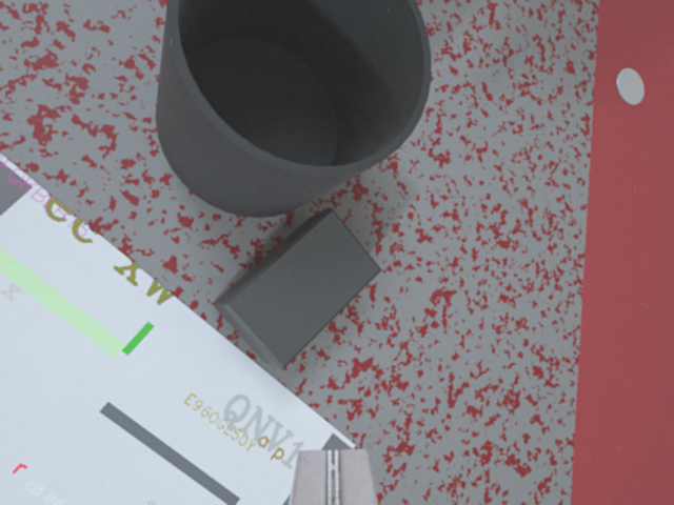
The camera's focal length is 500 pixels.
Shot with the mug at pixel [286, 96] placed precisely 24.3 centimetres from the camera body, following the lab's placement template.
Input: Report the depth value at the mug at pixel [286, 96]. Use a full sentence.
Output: Relative to the camera, the mug at pixel [286, 96] sits at a depth of 24.3 centimetres.
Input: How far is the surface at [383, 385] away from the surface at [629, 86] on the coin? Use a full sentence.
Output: From the surface at [629, 86] on the coin to the surface at [383, 385] it is 26.9 centimetres.
